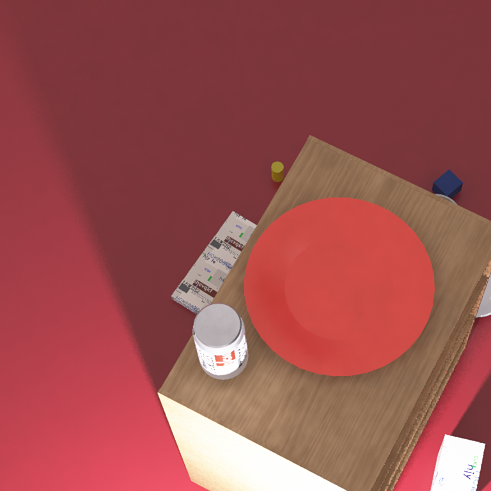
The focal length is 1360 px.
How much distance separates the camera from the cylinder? 2.36 m
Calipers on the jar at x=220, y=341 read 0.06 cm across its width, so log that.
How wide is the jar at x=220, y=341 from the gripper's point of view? I think there's been a mix-up: it looks like 0.06 m, not 0.06 cm.
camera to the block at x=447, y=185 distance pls 2.36 m
